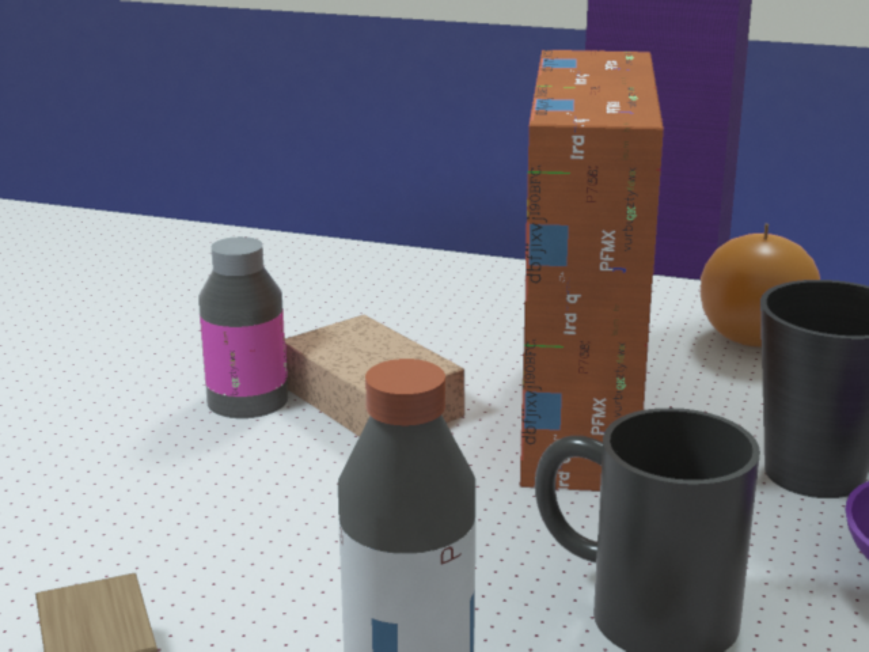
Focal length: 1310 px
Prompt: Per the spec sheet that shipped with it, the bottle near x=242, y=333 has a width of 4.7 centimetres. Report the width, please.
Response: I'll go with the given 4.7 centimetres.

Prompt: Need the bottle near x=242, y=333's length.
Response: 10.7 centimetres.

